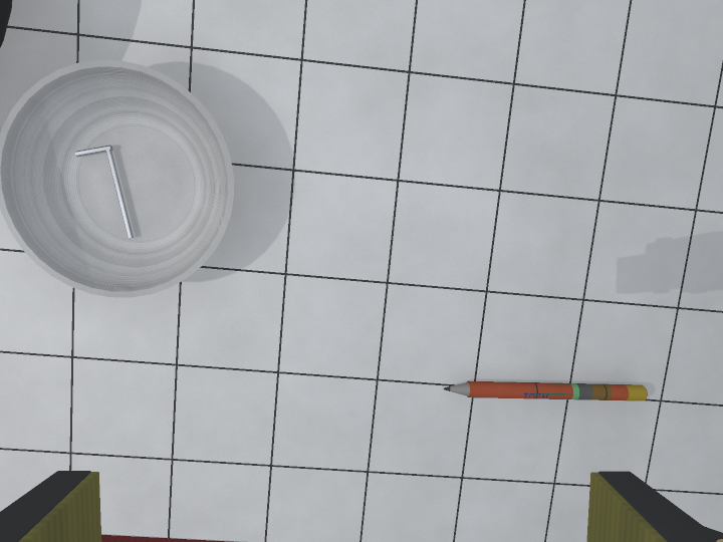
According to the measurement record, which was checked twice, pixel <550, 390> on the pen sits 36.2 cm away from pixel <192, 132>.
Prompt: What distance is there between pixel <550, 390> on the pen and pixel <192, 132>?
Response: It comes to 36.2 cm.

